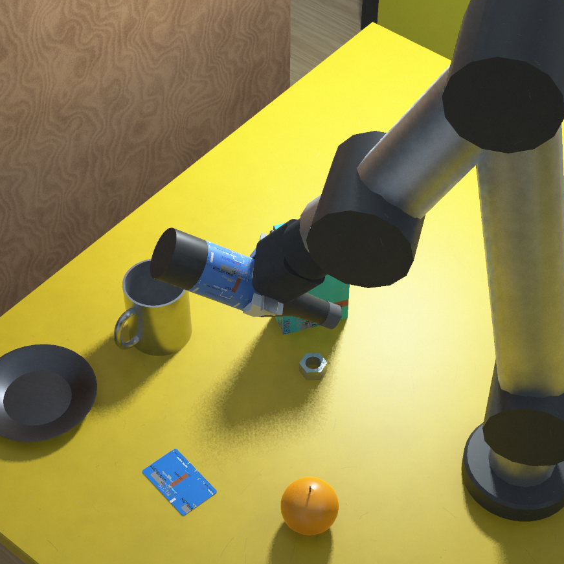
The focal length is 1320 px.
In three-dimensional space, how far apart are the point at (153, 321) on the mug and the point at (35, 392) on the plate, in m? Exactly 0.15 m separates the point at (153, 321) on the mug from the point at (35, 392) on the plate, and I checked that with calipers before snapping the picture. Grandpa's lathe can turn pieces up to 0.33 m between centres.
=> 0.15
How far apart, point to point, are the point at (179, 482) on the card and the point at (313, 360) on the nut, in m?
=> 0.21
